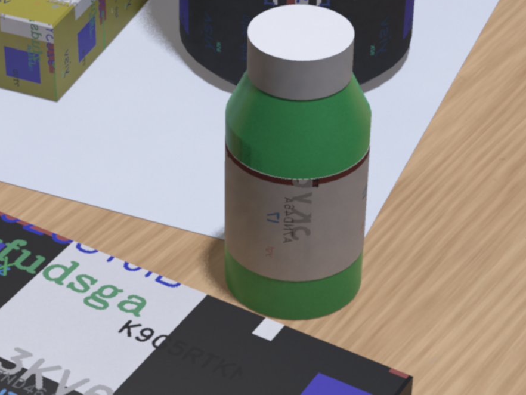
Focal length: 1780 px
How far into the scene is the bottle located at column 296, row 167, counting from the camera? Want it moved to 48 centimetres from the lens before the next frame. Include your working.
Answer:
Physical size ≈ 4.2 cm
Opposite edges: (225, 160), (368, 163)
Size in the image = √((368 - 225)² + (163 - 160)²) = 143 px
Distance from the camera = focal length · physical size / size in the image = 1780 · 4.2 / 143 = 52.3 cm
